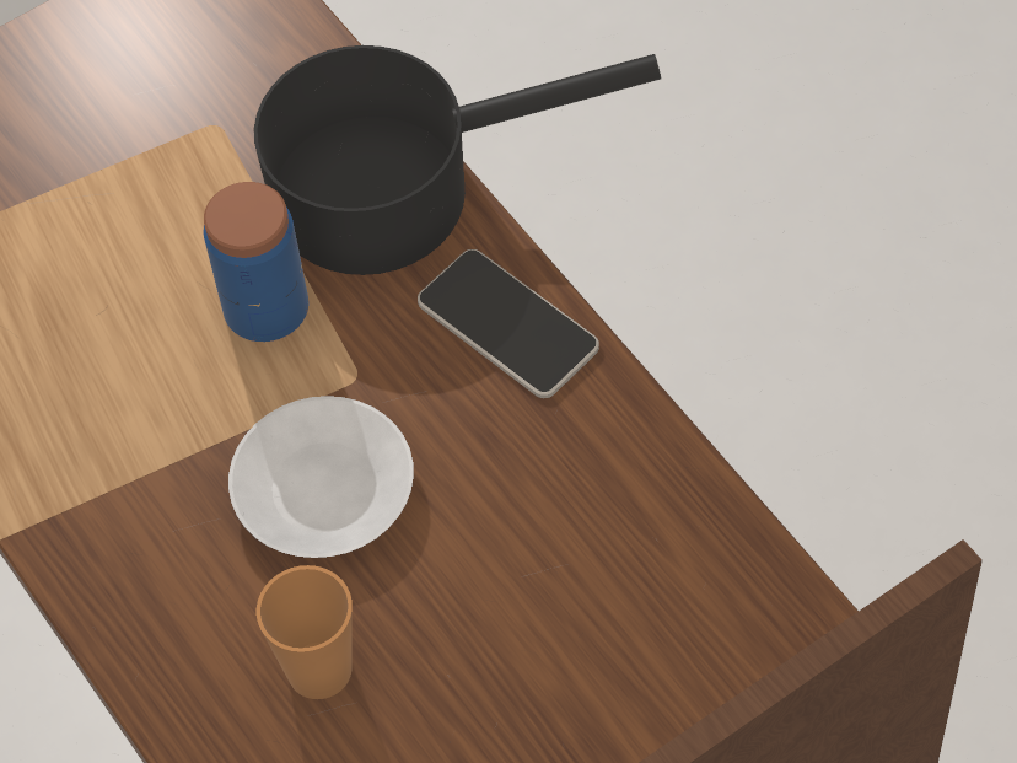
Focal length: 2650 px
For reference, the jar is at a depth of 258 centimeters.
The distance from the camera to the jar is 258 centimeters.
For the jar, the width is 9 centimeters.
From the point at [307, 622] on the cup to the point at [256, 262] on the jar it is 36 centimeters.
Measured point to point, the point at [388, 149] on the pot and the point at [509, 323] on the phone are 26 centimeters apart.
